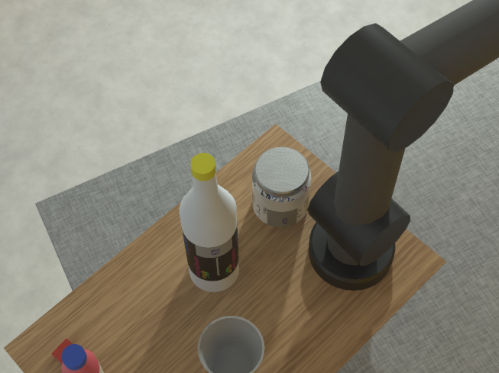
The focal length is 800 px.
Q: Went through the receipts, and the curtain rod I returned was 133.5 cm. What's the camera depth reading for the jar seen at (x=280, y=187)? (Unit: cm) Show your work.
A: Physical span ≈ 8.4 cm
Endpoints: (252, 187), (309, 187)
Apparent span = 309 − 252 = 57 px
Depth = focal length × physical span / apparent span = 800 × 8.4 / 57 = 117.9 cm
